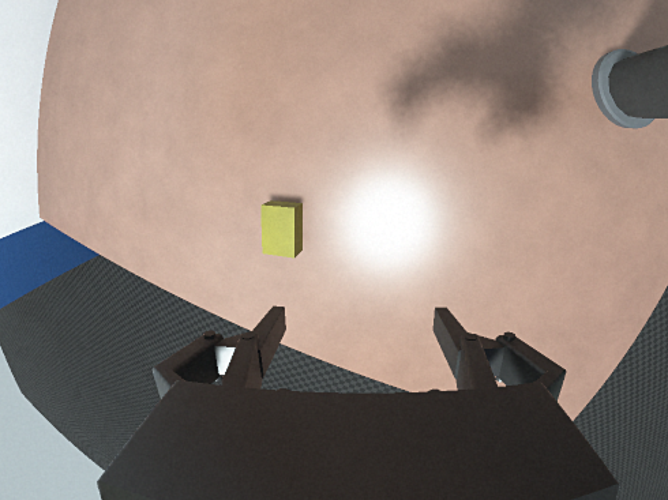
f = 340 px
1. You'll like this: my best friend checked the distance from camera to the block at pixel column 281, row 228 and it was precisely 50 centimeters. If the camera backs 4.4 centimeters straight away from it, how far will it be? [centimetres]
54.4
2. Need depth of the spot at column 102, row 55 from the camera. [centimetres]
52.4
